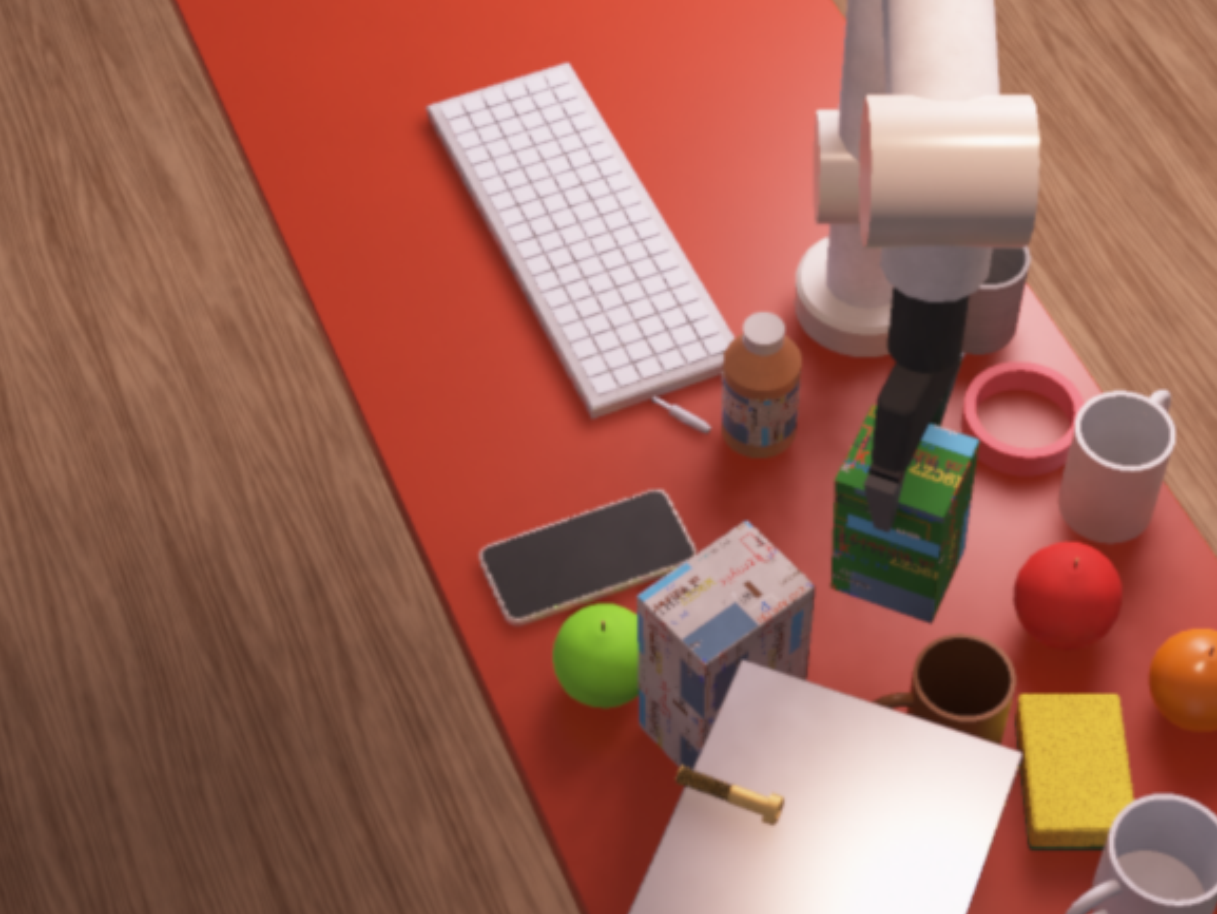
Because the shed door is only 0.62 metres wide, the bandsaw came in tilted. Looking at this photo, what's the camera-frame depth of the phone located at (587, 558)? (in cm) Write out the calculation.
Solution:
Physical span ≈ 14.8 cm
Edge pixels: (492, 589), (681, 525)
Apparent span = √((681 - 492)² + (589 - 525)²) = 200 px
Focal length ≈ 2270 px
Depth = focal length × physical span / apparent span = 2270 × 14.8 / 200 = 168.0 cm
